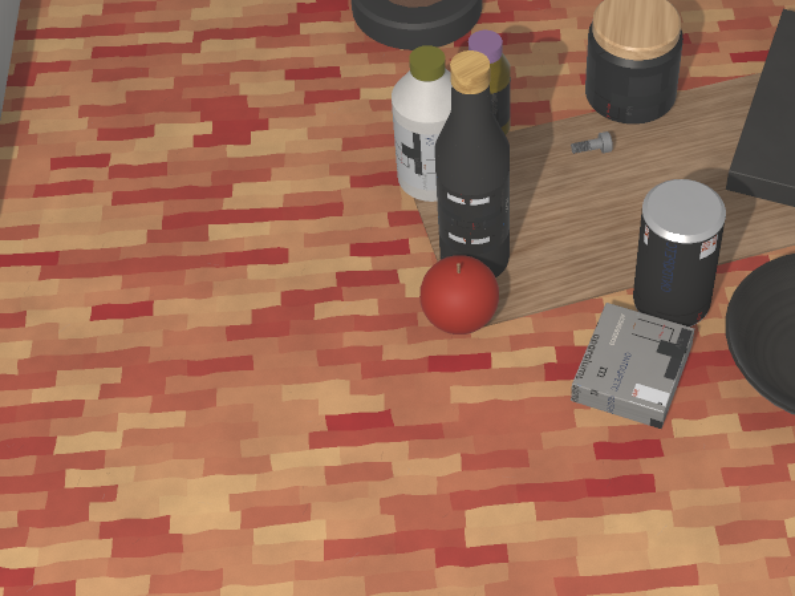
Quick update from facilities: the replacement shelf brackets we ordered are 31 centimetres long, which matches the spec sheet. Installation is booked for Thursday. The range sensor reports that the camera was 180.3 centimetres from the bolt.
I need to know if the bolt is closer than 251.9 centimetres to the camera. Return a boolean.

true

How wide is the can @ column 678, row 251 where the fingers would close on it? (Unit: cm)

around 8.3 centimetres

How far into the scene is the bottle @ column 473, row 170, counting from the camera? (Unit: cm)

around 154.9 centimetres

